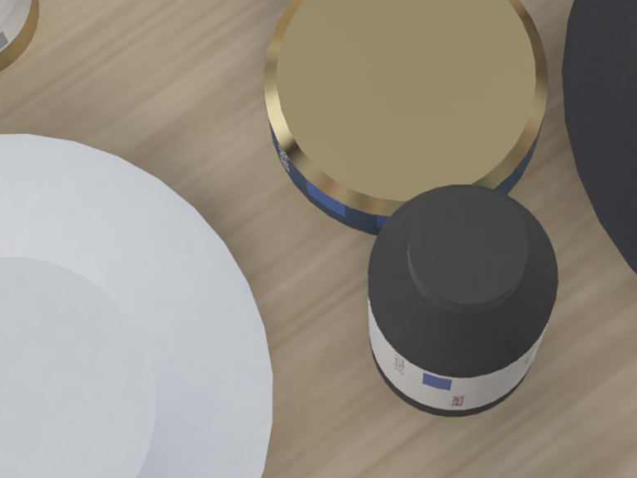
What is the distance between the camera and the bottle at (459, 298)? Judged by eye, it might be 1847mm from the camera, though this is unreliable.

around 519mm

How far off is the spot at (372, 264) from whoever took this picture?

around 557mm

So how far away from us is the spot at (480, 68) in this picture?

around 620mm

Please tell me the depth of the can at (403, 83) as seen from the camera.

around 619mm

